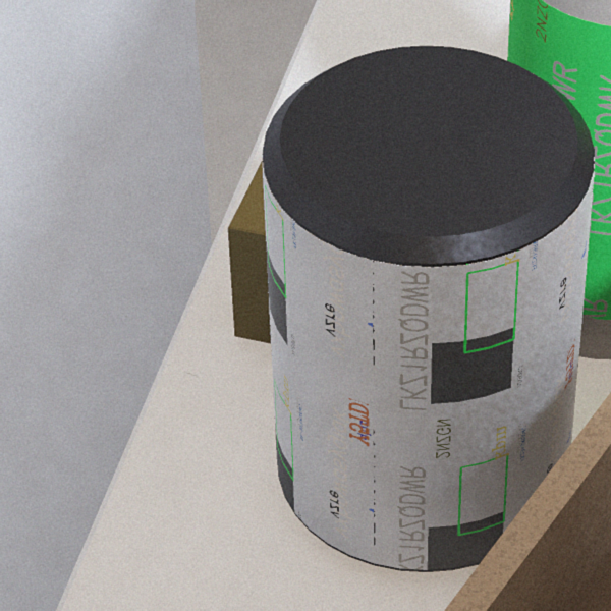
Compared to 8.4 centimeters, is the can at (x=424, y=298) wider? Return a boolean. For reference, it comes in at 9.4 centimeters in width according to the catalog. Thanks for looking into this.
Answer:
true
